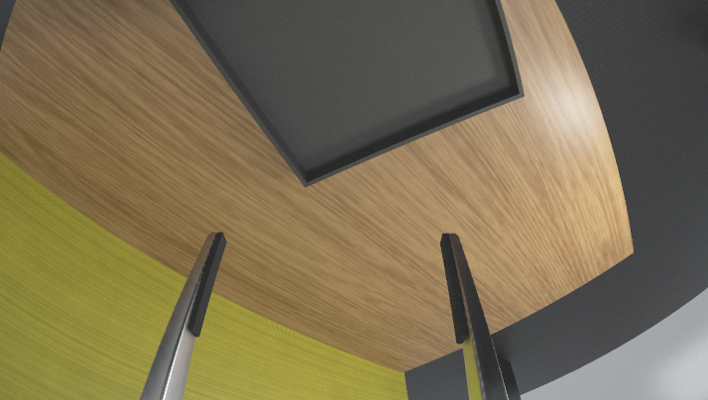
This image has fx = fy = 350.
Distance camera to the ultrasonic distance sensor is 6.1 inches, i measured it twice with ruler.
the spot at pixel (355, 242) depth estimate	21.5 inches
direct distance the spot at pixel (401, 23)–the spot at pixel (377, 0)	1.4 inches
